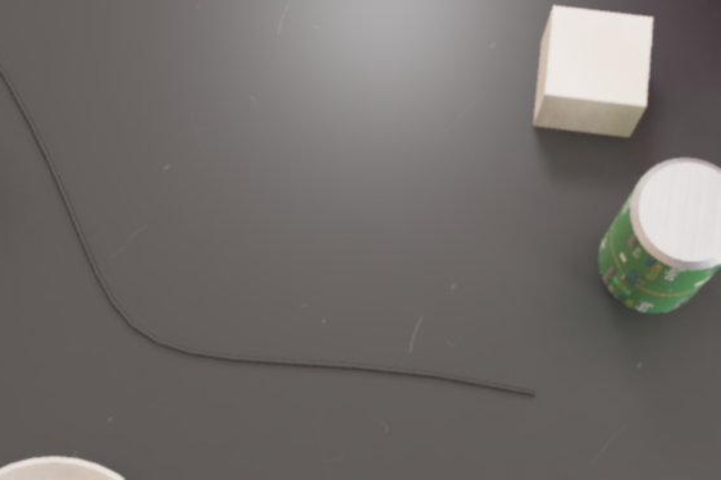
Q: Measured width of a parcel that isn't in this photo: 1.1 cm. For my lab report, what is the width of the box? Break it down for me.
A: Distance ~ 101.3 cm
Endpoints: (540, 65), (646, 78)
Apparent size = sqrt((646 - 540)**2 + (78 - 65)**2) = 107 px
Focal length ~ 1620 px
Real size = distance * apparent size / focal length = 101.3 * 107 / 1620 = 6.7 cm
